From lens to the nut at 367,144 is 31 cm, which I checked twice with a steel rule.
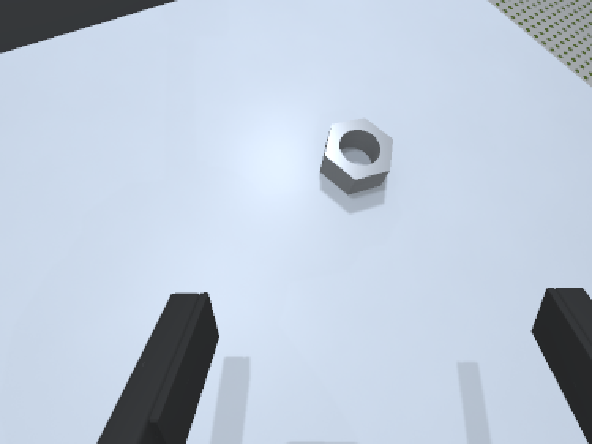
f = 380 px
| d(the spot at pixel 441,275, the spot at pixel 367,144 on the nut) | 12 cm |
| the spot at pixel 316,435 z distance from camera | 25 cm |
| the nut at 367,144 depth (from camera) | 31 cm |
